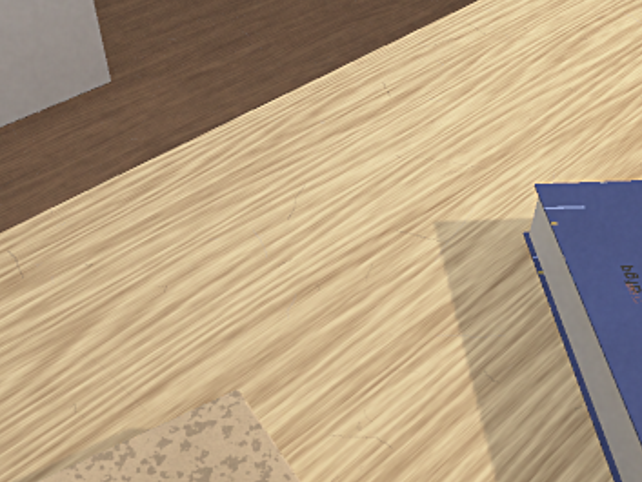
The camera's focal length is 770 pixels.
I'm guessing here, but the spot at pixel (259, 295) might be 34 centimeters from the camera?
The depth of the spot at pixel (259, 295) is 28.8 centimeters.
